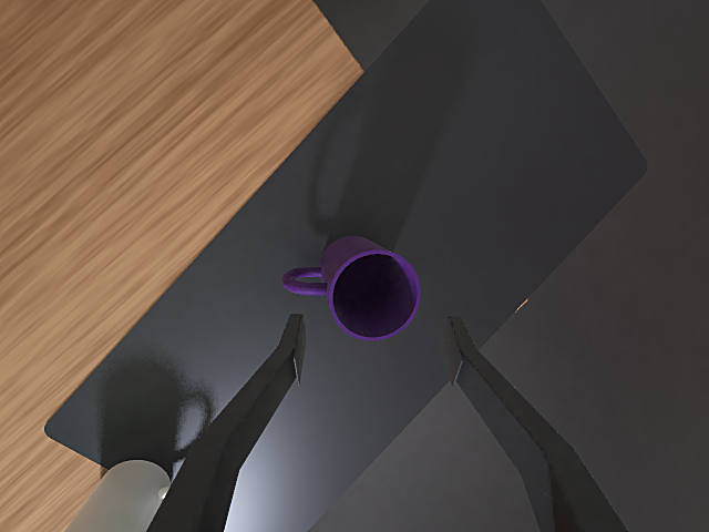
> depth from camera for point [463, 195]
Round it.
~0.36 m.
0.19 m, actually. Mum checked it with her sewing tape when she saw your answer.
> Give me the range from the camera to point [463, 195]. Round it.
0.19 m.
